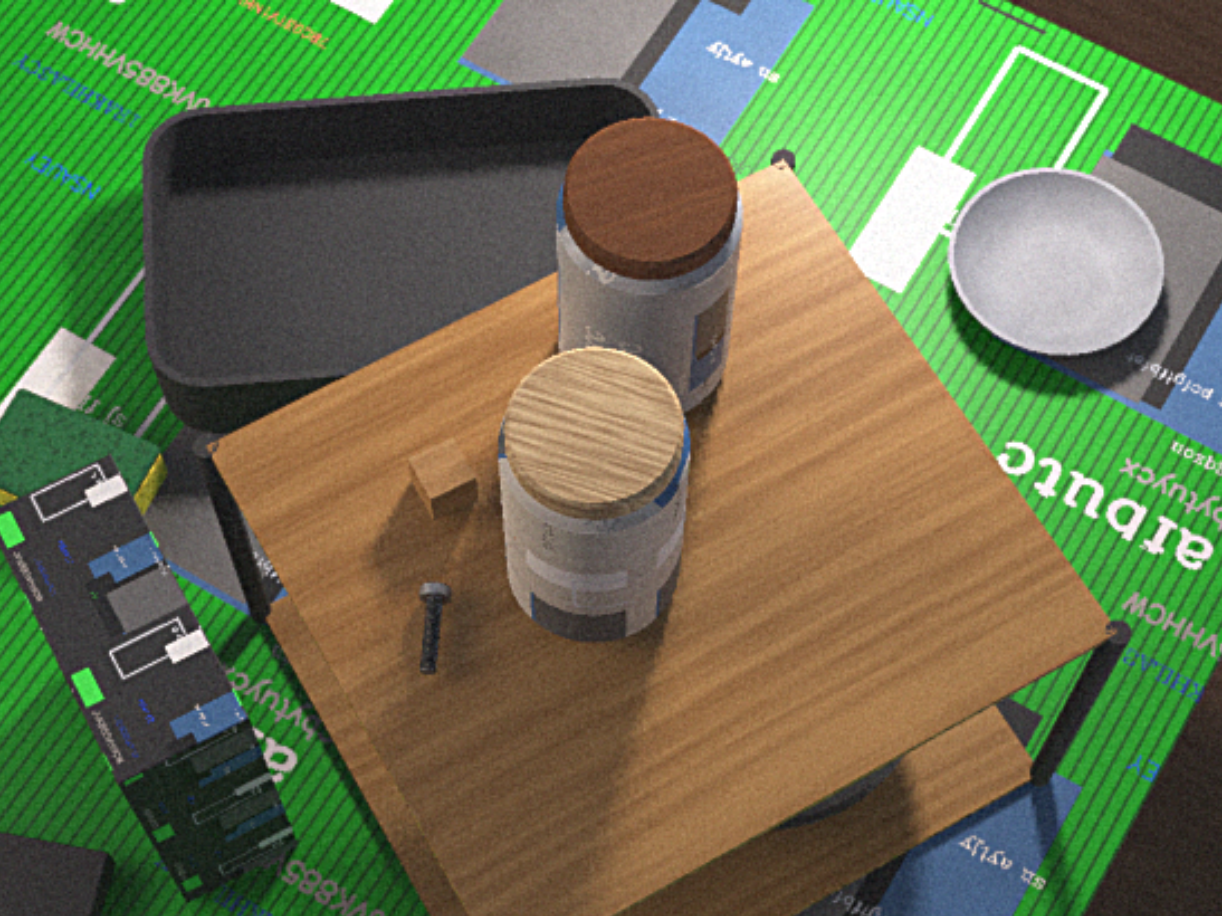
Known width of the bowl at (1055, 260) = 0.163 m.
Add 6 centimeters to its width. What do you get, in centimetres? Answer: 22.3 centimeters.
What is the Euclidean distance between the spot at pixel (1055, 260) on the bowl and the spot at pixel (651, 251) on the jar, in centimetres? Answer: 63.3 centimeters.
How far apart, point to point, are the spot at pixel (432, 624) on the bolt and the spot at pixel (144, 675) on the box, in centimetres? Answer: 17.9 centimeters.
